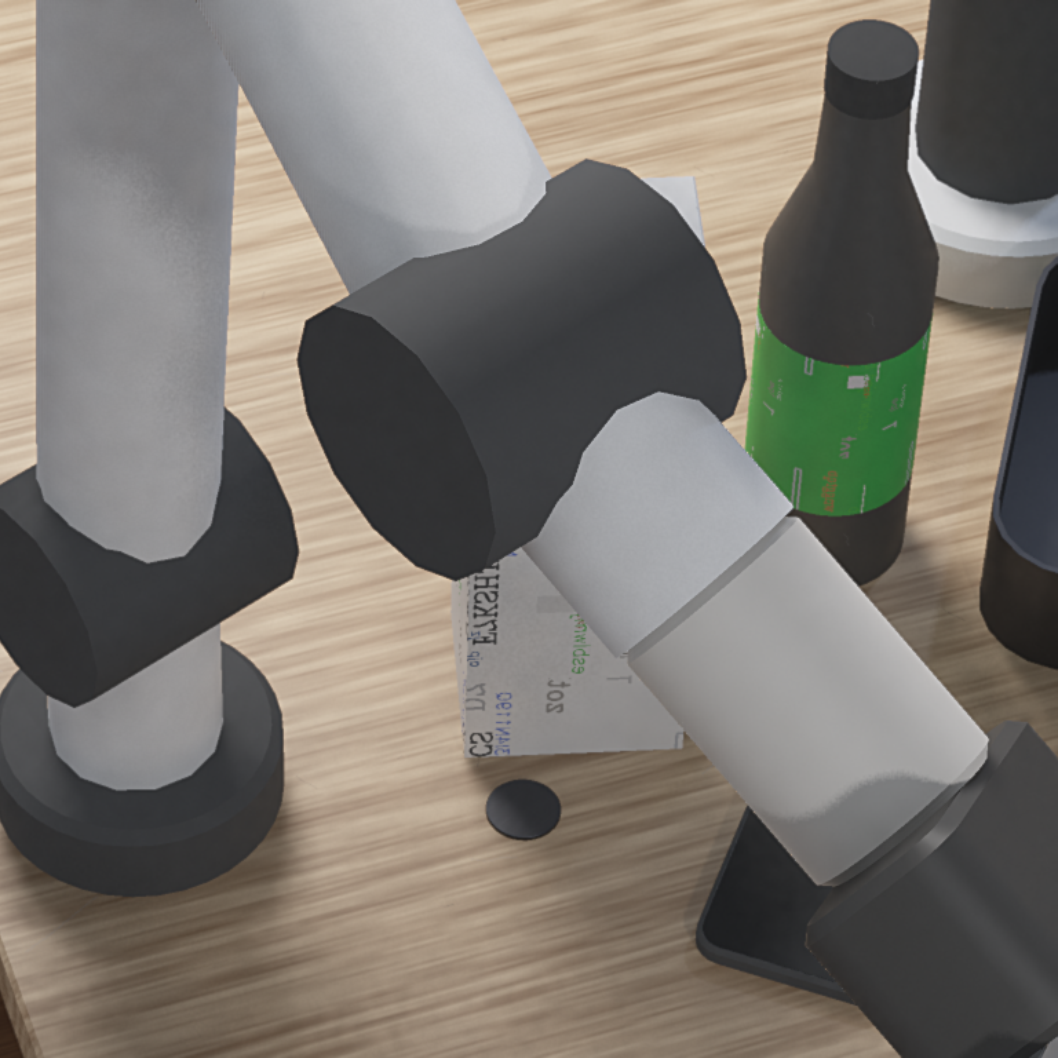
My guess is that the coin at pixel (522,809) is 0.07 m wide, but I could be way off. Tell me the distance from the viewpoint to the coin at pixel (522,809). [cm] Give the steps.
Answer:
Actual span ≈ 2.5 cm
Edges: (486, 810), (559, 810)
Apparent span = 559 − 486 = 73 px
Focal length ≈ 4750 px
Depth = focal length × actual span ÷ apparent span = 4750 × 2.5 ÷ 73 = 162.7 cm
